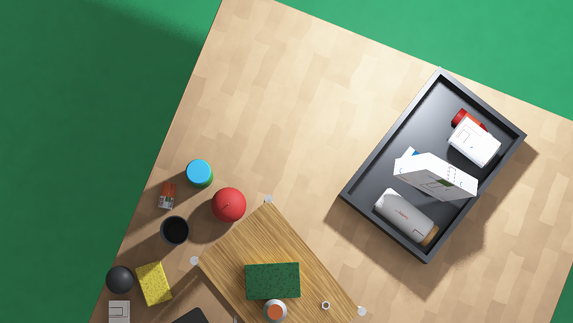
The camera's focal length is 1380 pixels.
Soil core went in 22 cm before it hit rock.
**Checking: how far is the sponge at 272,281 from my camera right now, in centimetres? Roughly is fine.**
275 cm

